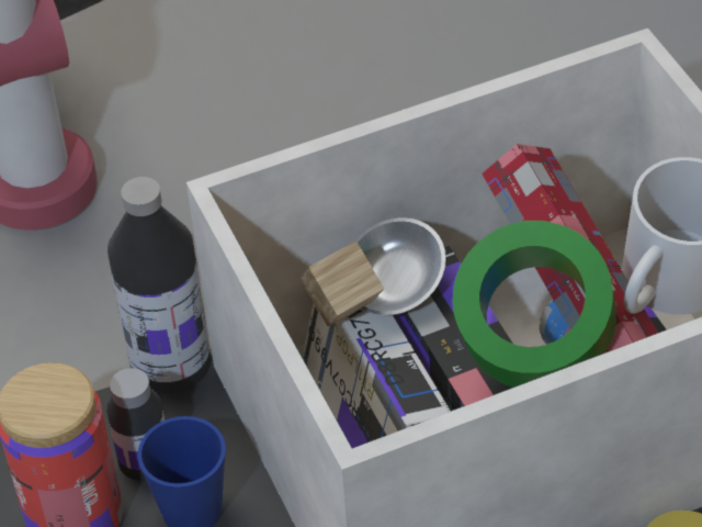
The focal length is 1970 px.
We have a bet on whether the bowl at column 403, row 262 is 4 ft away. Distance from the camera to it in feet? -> approx. 5.2 ft
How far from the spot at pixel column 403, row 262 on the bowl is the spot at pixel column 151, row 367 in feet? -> approx. 0.7 ft
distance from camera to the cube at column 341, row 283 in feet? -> approx. 4.9 ft
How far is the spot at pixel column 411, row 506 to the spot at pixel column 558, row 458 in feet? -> approx. 0.4 ft
